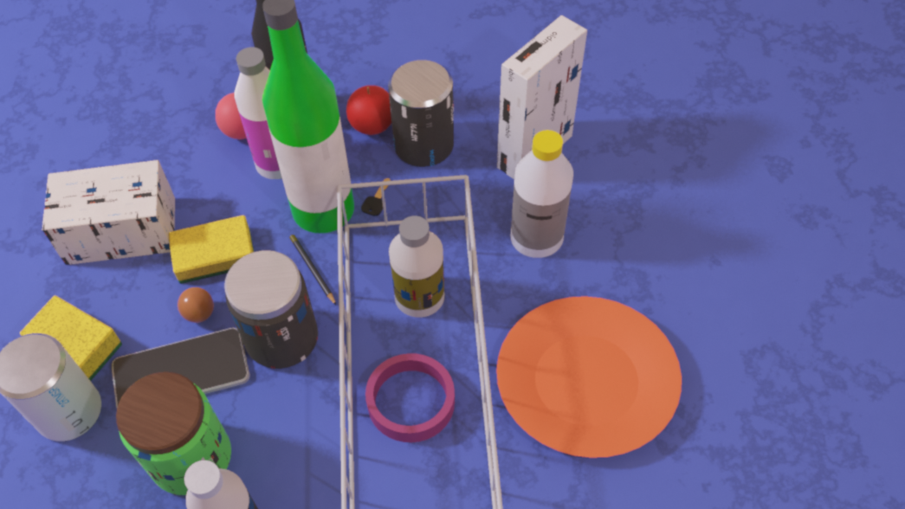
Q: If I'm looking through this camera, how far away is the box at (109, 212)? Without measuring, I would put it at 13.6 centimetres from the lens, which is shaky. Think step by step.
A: True span ≈ 14.9 cm
Edge pixels: (43, 221), (174, 204)
Span in pixels = √((174 − 43)² + (221 − 204)²) = 132 px
Focal length ≈ 910 px
Distance = focal length × true span / span in pixels = 910 × 14.9 / 132 = 102.7 cm
